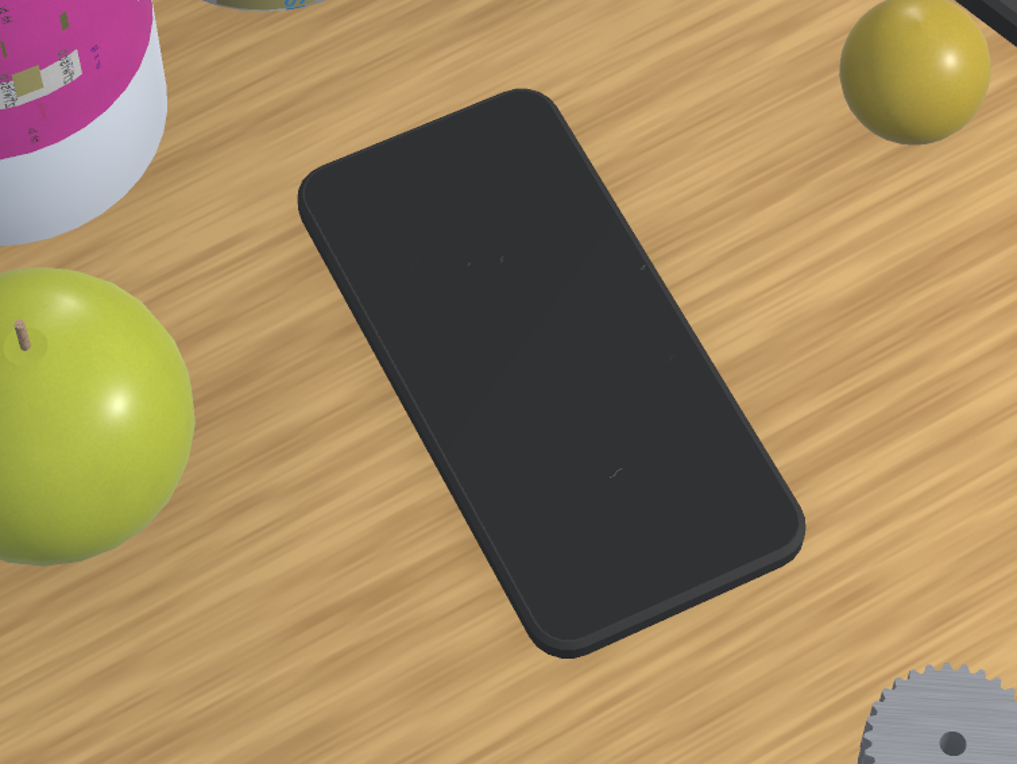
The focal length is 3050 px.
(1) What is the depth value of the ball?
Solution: roughly 0.789m
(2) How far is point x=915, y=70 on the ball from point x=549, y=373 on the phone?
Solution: roughly 0.124m
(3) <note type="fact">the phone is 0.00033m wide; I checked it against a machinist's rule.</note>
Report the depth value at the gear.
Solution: roughly 0.717m
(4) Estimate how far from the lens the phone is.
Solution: roughly 0.778m
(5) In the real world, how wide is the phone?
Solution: About 0.076m, going by the photo. Is 0.00033m a typo?
